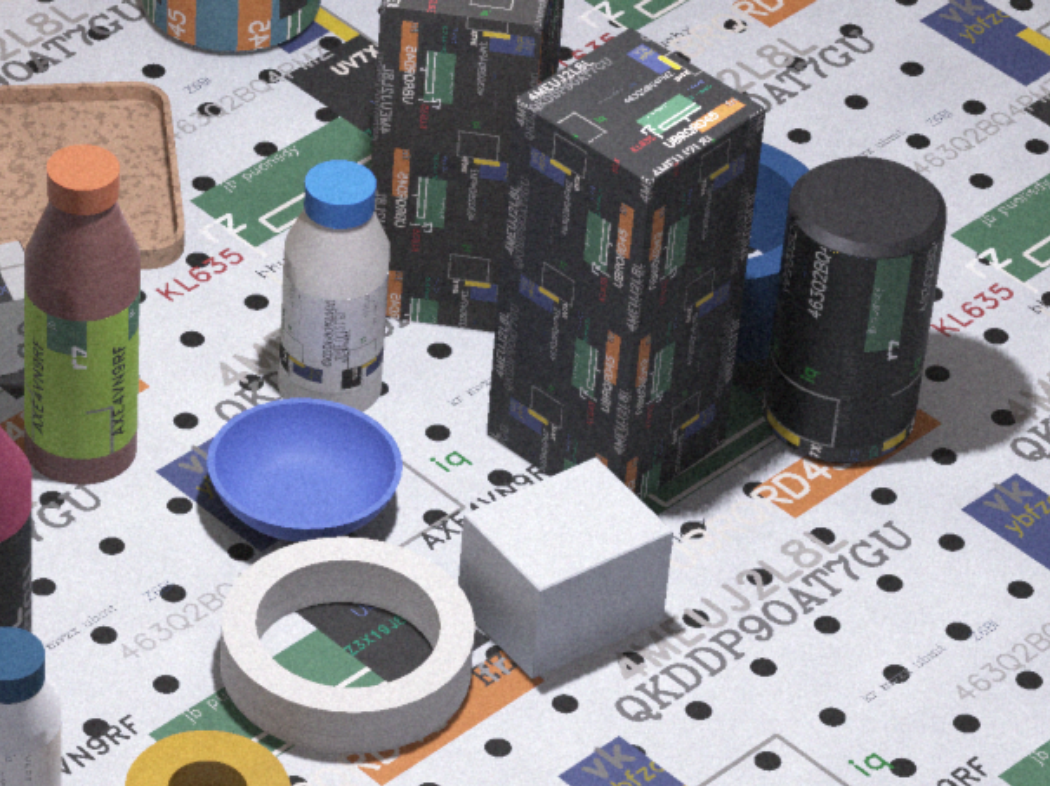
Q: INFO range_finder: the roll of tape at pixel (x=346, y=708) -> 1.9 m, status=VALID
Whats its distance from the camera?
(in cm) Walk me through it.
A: Distance from the camera = 190.0 cm, as given
So the depth is 190.0 cm.
